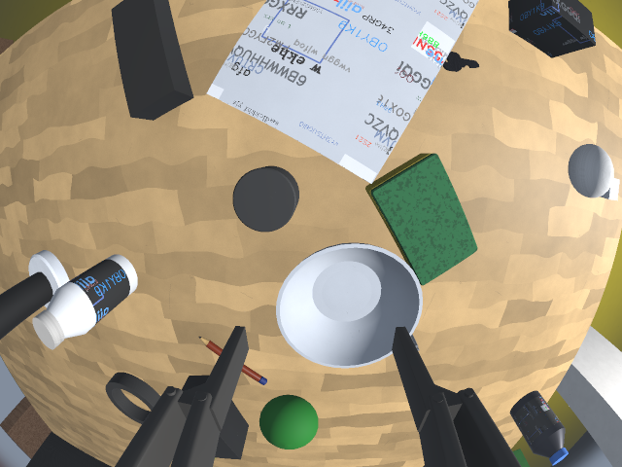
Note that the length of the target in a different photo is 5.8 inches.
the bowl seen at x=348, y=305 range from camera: 9.5 inches
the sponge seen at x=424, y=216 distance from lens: 7.5 inches
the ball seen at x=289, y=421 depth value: 9.1 inches
